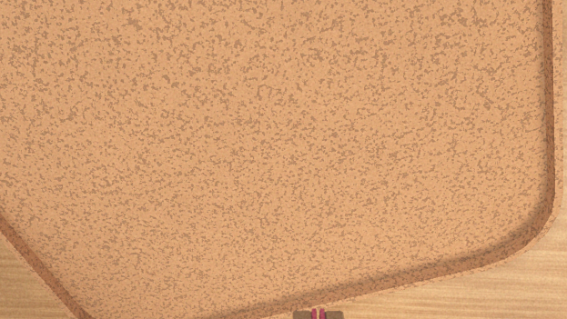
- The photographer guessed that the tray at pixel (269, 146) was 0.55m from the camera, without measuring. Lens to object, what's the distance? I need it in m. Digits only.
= 0.233
